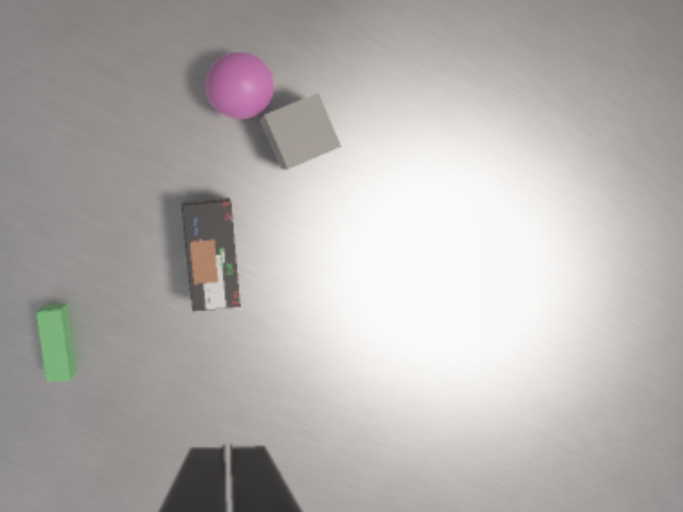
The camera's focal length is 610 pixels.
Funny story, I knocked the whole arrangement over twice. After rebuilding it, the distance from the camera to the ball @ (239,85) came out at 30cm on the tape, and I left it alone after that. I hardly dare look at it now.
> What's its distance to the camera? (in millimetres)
300
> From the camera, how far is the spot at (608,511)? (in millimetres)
442
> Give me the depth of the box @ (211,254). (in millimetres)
319
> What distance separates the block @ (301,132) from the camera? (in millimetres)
316
